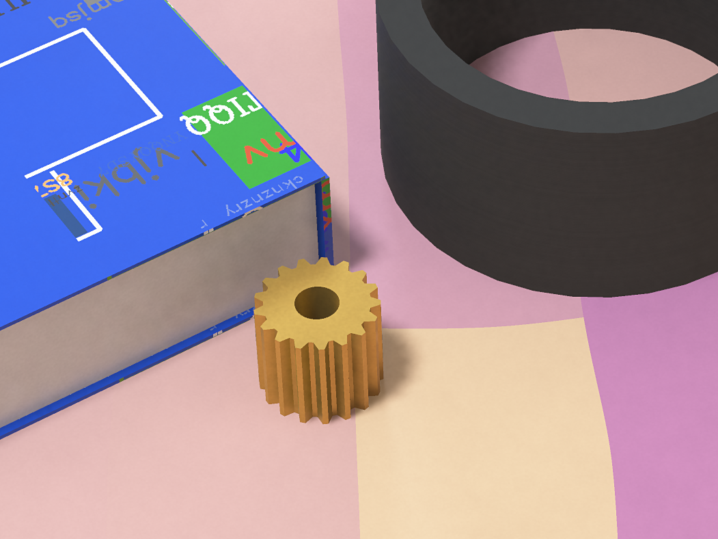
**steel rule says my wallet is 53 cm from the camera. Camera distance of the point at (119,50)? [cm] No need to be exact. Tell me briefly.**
That's 74 cm.

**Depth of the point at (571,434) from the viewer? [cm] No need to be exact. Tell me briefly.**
Maybe 70 cm.

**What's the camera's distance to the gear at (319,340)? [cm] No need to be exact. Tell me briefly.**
Roughly 69 cm.

